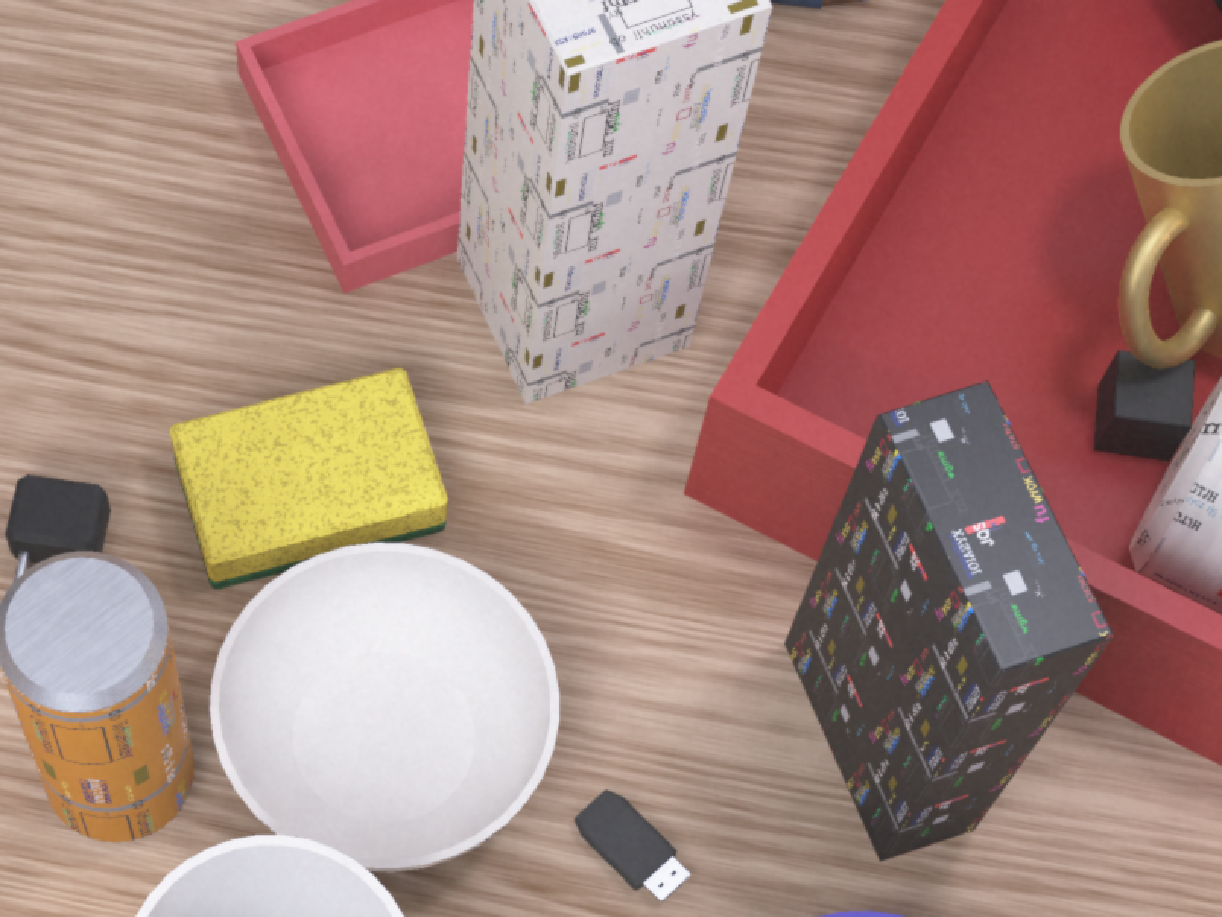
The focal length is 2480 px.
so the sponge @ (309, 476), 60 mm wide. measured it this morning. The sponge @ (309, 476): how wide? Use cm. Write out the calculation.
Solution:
True span = 6.0 cm (as stated)
Answer: 6.0 cm
